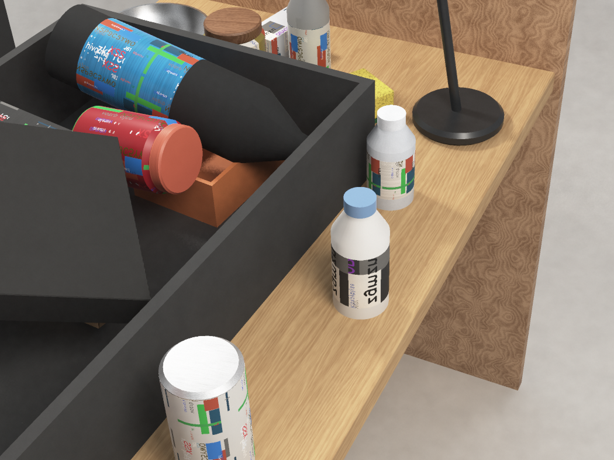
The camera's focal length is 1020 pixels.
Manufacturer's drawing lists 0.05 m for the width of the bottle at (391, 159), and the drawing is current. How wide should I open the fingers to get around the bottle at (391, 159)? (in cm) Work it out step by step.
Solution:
True span ≈ 5.0 cm (from the question)
So the width is 5.0 cm.
